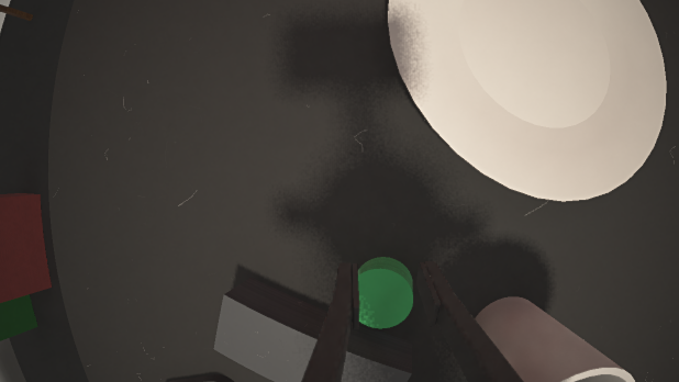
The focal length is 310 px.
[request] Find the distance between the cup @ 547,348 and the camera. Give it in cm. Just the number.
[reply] 9
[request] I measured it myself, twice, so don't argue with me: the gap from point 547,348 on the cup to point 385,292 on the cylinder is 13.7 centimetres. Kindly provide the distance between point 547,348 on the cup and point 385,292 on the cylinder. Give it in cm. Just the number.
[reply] 13.7
